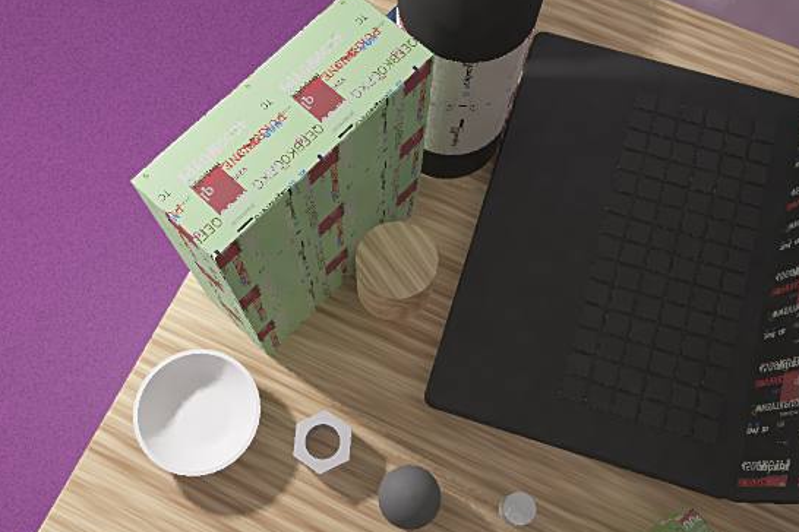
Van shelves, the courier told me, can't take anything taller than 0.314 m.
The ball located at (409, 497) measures 0.04 m across.
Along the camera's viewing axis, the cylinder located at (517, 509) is 0.519 m out.
